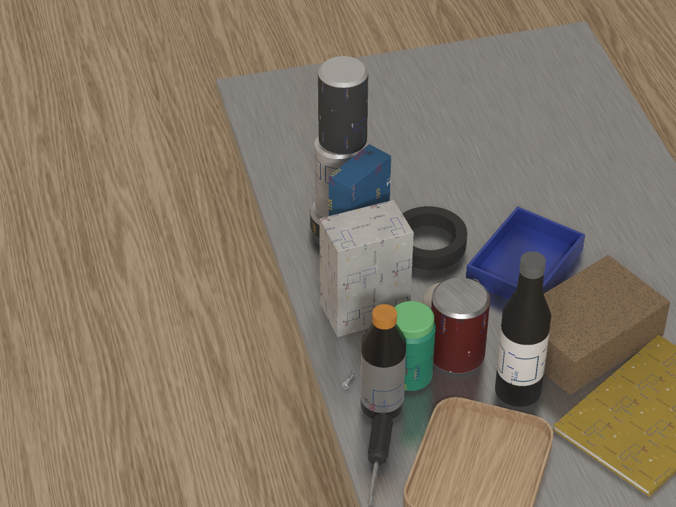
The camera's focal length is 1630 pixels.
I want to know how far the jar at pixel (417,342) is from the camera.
2.04 m
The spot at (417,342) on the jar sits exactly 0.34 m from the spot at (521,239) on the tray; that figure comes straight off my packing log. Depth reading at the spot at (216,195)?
3.41 m
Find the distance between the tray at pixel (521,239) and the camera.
2.31 m
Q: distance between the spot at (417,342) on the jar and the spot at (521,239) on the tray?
0.34 m
